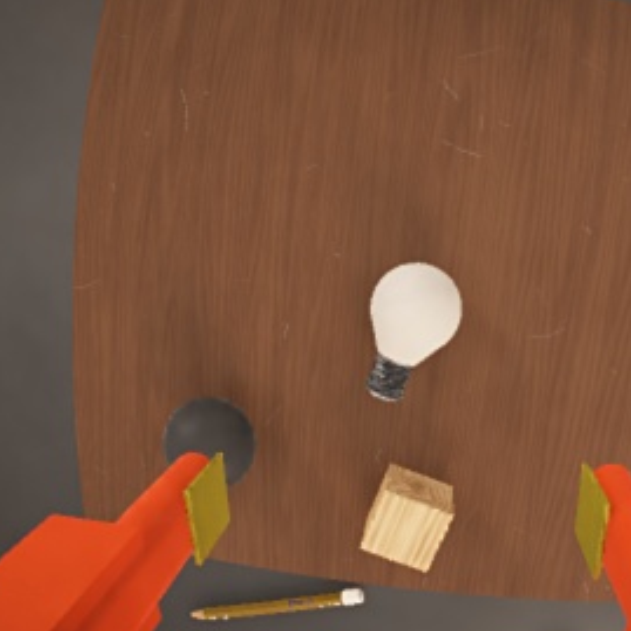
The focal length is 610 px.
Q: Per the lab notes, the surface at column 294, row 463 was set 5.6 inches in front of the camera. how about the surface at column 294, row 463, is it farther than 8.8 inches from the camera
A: Nope.
